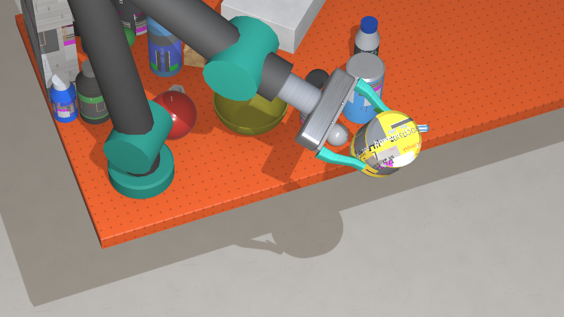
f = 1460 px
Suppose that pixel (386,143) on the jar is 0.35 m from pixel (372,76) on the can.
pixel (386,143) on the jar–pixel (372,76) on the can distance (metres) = 0.35
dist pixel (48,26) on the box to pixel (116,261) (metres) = 0.99
